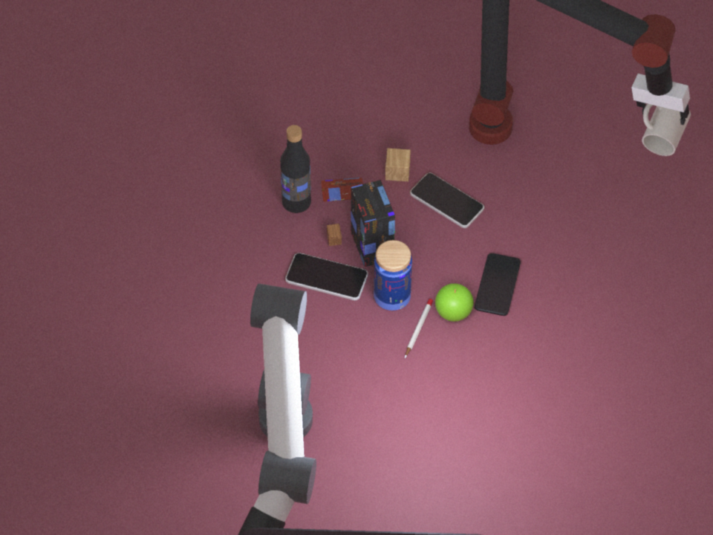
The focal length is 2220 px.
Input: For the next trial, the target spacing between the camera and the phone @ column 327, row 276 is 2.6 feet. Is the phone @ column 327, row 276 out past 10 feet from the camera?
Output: yes
